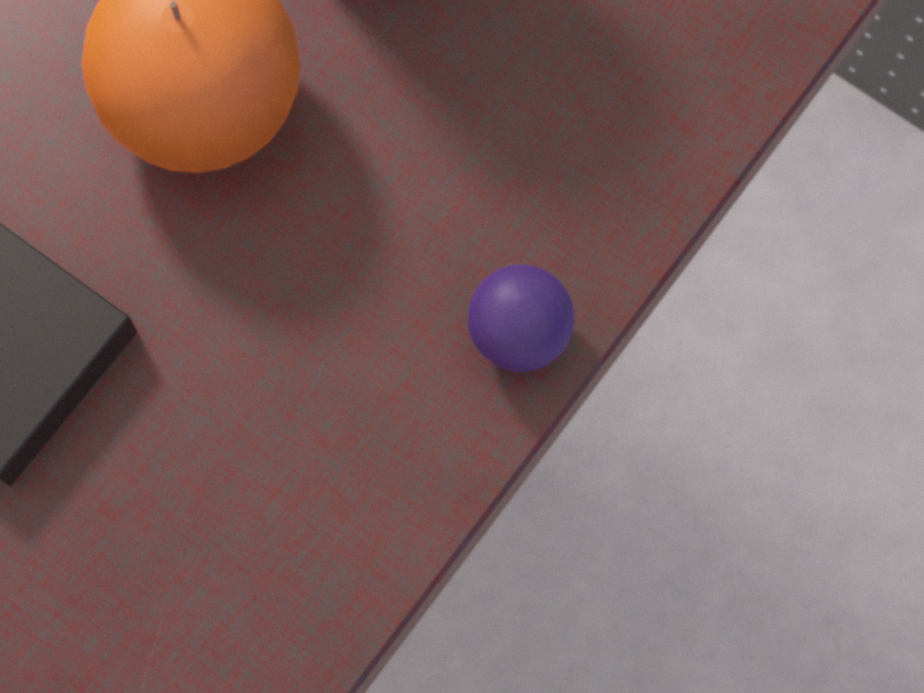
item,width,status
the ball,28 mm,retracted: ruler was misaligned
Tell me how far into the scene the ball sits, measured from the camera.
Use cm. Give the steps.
Actual size ~ 3.8 cm
Opposite edges: (468, 318), (573, 318)
Size in pixels = 573 - 468 = 105 px
Focal length ~ 1850 px
Depth = focal length * actual size / size in pixels = 1850 * 3.8 / 105 = 67.0 cm
